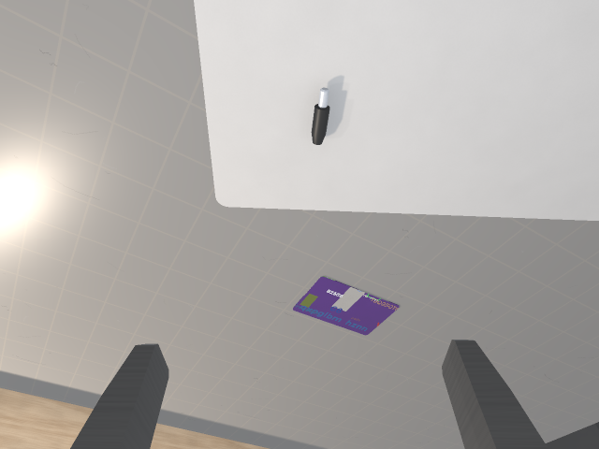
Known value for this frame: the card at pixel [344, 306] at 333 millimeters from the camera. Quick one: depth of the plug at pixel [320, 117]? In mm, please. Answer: That's 214 millimetres.
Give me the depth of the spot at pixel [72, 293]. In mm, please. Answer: 323 millimetres.
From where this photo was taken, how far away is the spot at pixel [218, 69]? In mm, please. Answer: 206 millimetres from the camera.
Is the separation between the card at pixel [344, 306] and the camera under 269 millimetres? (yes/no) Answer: No.
